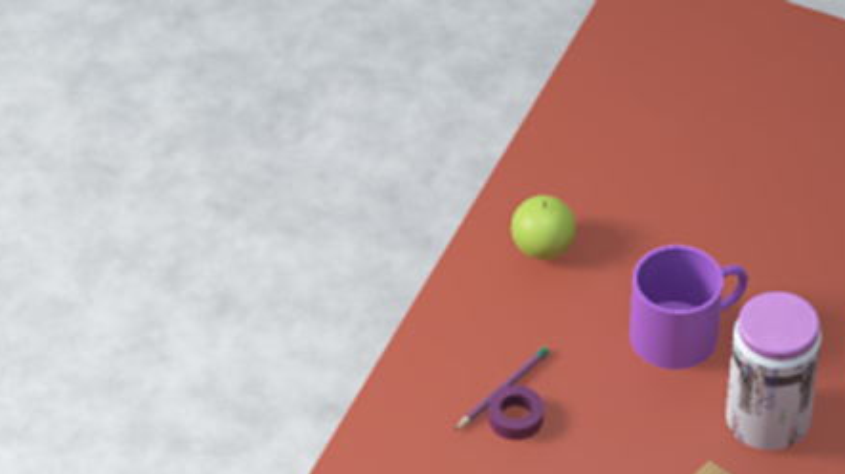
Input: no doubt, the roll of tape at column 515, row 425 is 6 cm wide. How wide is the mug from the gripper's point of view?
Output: 10 cm
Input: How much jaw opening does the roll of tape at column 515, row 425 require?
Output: It's 6 cm.
